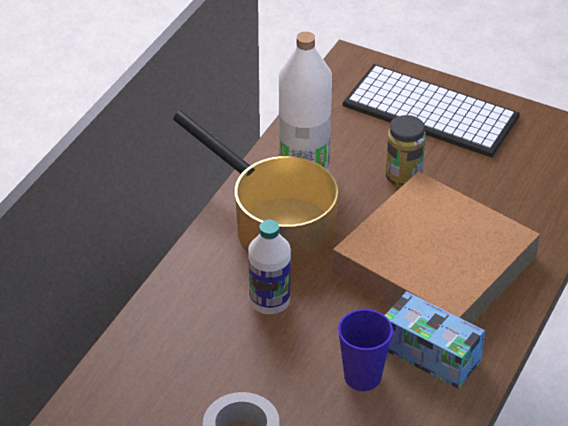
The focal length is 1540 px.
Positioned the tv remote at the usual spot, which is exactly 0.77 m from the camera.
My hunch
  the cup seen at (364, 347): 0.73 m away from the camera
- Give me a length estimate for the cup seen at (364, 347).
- 0.12 m
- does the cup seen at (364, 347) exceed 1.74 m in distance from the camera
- yes
